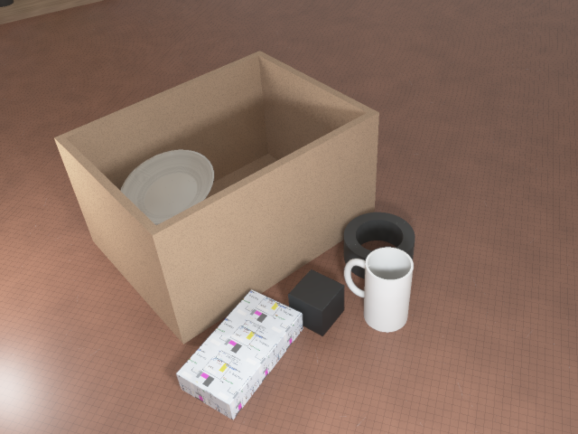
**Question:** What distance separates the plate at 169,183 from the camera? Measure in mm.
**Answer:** 998 mm.

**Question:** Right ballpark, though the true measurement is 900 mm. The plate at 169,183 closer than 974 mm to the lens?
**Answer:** Yes.

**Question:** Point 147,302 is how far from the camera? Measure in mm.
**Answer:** 856 mm.

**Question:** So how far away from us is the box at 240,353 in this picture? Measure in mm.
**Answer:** 743 mm.

